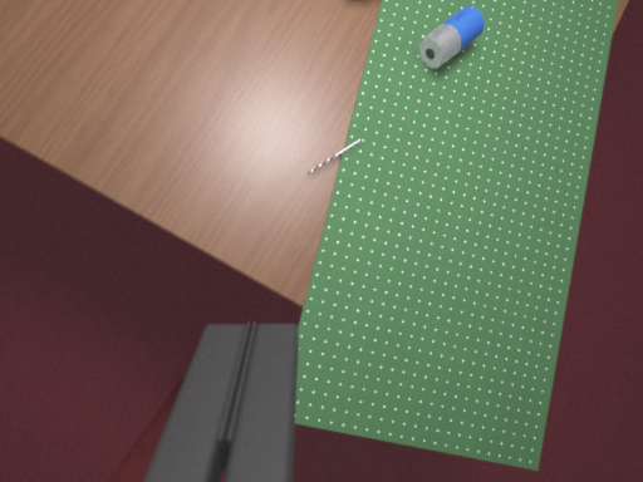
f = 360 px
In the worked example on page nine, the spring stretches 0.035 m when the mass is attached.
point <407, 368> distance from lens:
0.364 m.
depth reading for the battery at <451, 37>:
0.363 m.
